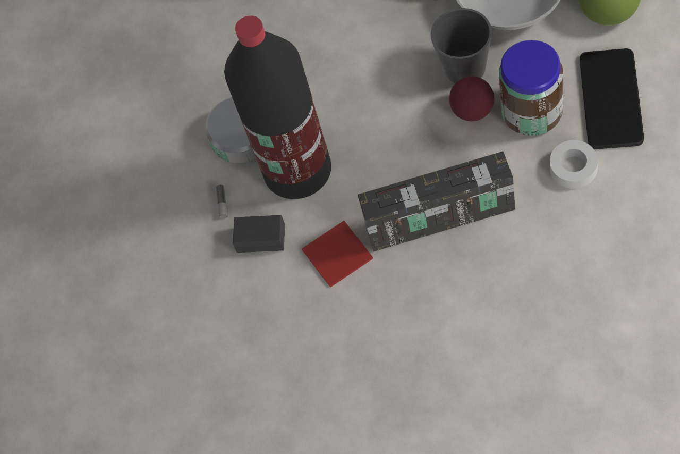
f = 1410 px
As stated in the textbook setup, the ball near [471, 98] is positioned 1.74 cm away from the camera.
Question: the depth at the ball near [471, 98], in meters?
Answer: That 1.74 cm doesn't fit this picture. I'd estimate 1.74 meters.

